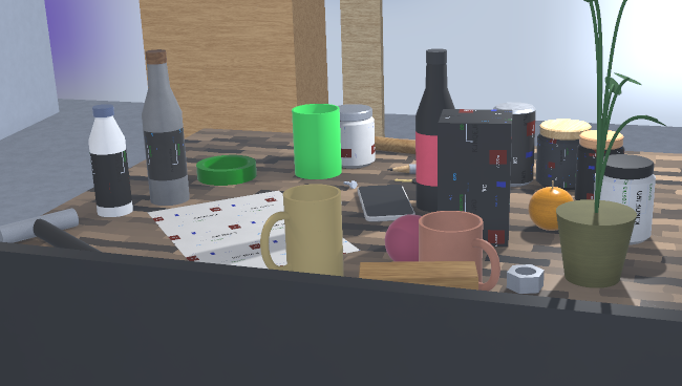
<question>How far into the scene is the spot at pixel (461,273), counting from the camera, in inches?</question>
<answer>38.4</answer>
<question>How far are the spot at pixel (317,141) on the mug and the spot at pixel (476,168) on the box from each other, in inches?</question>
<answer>15.3</answer>
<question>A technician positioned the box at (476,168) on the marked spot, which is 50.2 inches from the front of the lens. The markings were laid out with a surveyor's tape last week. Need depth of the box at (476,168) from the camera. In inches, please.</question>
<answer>50.2</answer>
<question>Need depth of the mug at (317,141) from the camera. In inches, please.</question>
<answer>63.7</answer>
